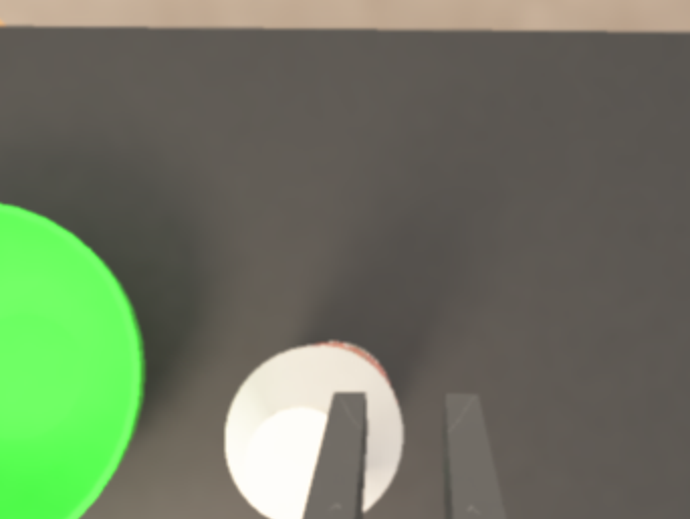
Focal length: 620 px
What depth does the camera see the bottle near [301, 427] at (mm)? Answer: ~177 millimetres
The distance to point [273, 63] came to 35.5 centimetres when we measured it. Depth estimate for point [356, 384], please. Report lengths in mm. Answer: ~212 millimetres
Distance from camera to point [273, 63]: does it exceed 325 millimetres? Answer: yep
